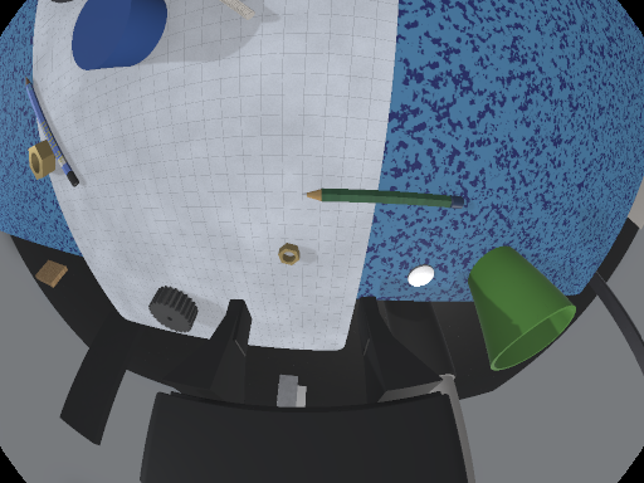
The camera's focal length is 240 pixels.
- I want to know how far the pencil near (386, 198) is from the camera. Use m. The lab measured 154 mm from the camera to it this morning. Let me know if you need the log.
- 0.154m
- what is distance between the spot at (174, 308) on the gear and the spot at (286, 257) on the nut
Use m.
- 0.139m
